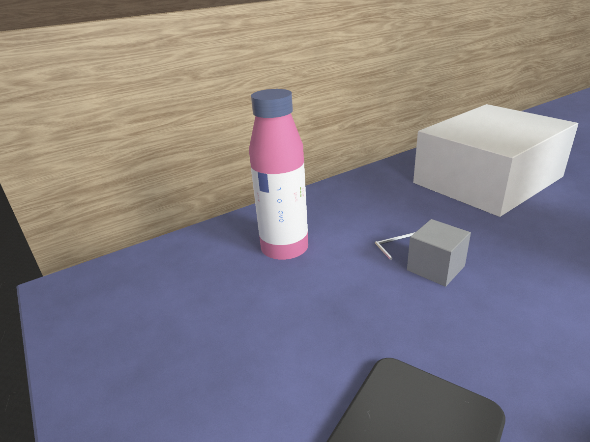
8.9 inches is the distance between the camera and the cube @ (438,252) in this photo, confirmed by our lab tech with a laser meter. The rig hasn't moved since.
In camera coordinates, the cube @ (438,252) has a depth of 8.9 inches.
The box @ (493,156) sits 10.9 inches from the camera.
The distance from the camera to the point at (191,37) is 18.7 inches.
